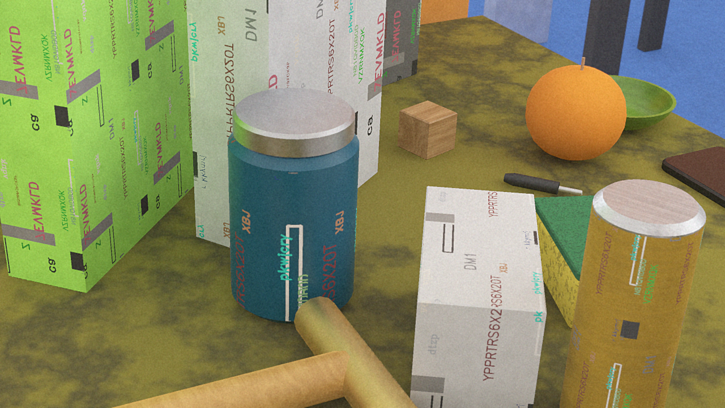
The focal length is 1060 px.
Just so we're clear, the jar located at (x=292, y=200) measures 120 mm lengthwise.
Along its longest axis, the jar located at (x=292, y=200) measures 120 mm.
